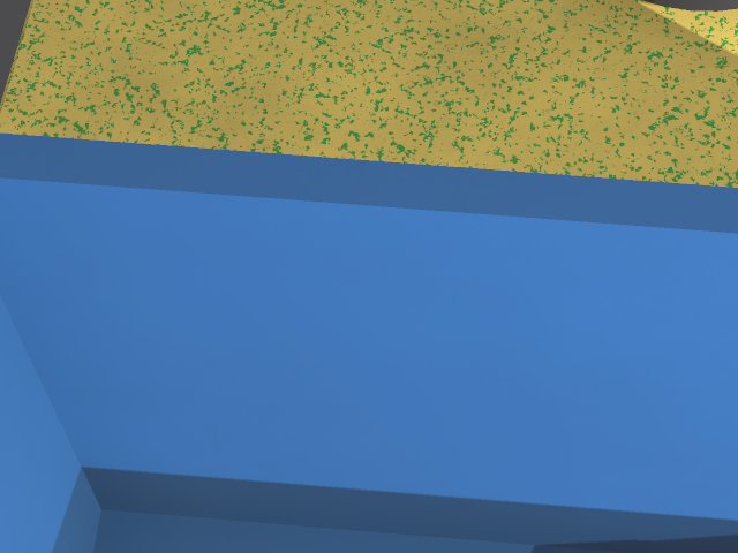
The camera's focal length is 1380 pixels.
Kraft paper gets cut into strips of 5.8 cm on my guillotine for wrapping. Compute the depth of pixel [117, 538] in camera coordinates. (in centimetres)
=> 48.5 cm
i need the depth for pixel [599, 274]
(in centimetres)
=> 31.5 cm
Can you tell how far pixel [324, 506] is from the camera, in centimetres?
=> 46.8 cm
